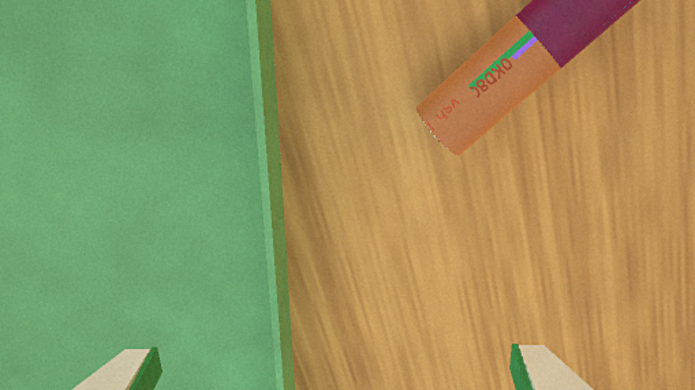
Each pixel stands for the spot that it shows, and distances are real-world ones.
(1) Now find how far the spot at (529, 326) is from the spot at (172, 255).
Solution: approx. 5.5 inches
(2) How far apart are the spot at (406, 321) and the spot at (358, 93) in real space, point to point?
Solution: approx. 3.7 inches
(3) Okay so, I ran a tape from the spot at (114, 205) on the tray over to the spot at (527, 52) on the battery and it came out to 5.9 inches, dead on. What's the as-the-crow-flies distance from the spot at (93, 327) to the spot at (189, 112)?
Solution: approx. 4 inches
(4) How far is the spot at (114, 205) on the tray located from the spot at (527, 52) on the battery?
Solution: 5.9 inches
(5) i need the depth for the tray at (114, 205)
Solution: approx. 8.5 inches
